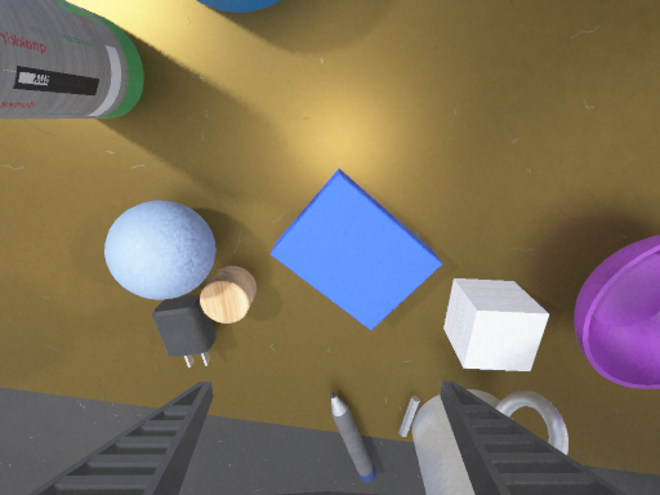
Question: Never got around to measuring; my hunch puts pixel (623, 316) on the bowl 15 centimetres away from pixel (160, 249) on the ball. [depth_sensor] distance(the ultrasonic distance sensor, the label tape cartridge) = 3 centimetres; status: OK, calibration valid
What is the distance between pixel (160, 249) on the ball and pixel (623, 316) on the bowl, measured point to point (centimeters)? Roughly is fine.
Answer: 30

